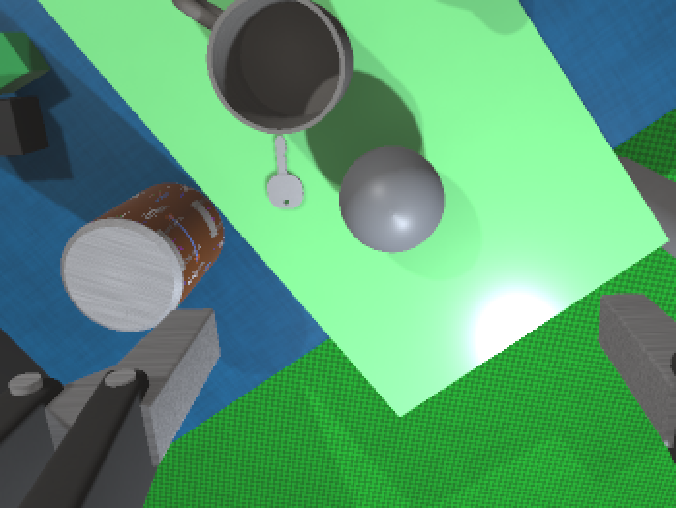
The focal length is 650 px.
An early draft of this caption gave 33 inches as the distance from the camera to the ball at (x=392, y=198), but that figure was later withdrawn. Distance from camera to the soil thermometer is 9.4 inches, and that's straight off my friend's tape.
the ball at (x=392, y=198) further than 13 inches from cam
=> yes
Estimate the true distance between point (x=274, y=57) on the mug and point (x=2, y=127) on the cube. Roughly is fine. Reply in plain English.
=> About 7 inches, straight-line.
